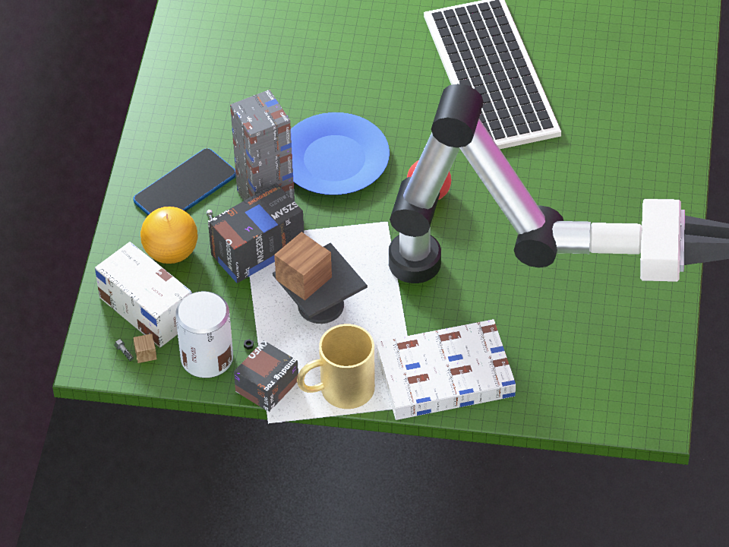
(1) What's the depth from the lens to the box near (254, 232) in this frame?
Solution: 356 cm.
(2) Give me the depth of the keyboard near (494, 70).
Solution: 384 cm.
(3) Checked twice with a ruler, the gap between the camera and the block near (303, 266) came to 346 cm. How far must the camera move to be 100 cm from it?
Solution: 246 cm.
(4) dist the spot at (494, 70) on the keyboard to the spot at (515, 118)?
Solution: 10 cm.
